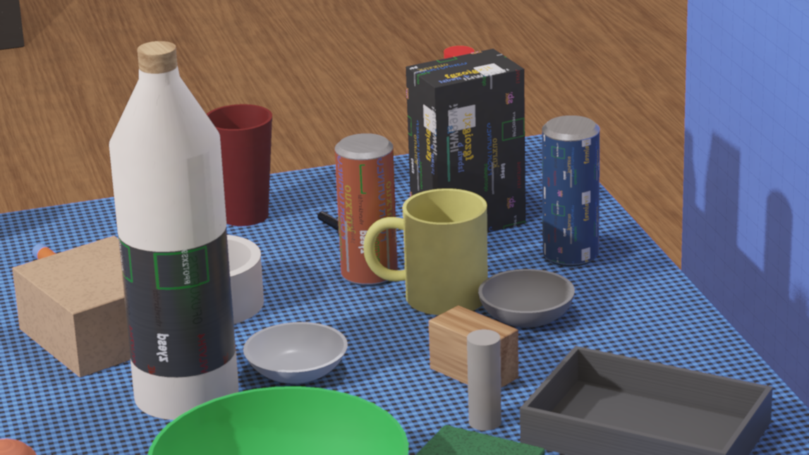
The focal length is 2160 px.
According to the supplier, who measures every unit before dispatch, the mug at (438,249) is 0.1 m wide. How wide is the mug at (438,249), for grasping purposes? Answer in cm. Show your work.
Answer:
Physical size ≈ 10.0 cm (given)
No estimate is needed, so the answer is 10.0 cm.
